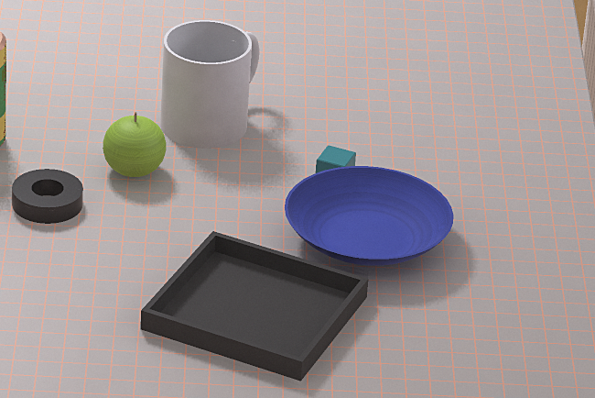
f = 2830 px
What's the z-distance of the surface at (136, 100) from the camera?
2.99 metres
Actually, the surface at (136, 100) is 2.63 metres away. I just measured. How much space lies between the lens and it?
2.63 metres
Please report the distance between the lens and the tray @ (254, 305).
2.36 metres
